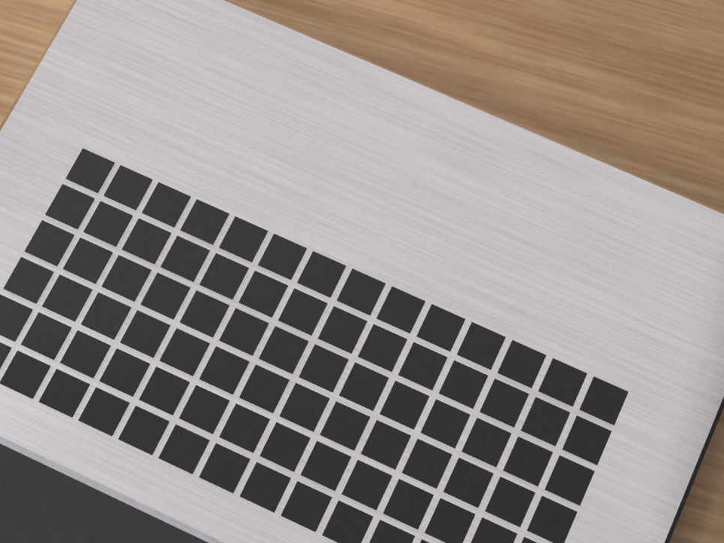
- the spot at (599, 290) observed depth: 722 mm
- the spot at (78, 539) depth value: 622 mm
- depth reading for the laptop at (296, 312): 715 mm
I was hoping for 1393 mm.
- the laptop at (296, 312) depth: 715 mm
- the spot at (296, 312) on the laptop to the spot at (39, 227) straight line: 120 mm
